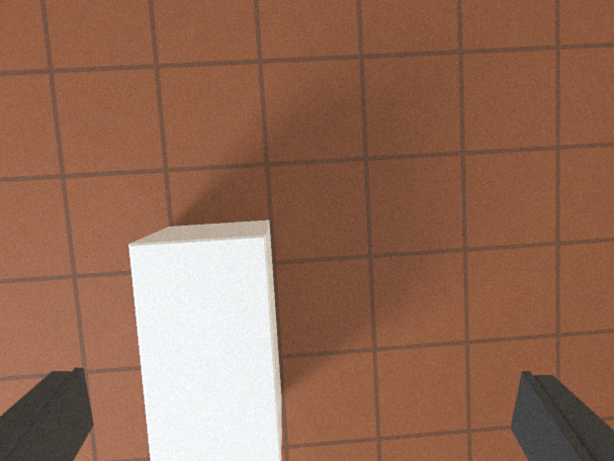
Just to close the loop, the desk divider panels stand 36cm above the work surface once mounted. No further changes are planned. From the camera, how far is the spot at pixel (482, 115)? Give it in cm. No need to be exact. The depth is 23cm.
